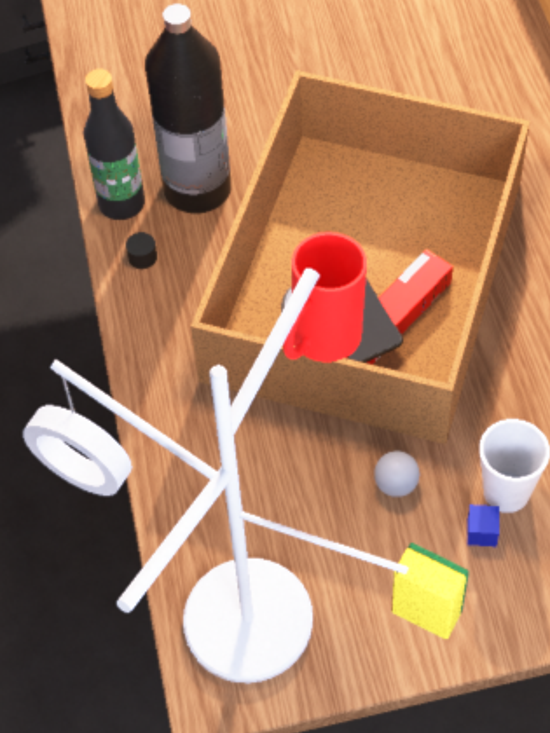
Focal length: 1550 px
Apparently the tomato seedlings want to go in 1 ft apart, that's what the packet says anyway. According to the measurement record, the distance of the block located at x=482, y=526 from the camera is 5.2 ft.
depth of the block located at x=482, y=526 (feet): 5.2
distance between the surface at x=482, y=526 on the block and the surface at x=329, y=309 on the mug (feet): 1.3
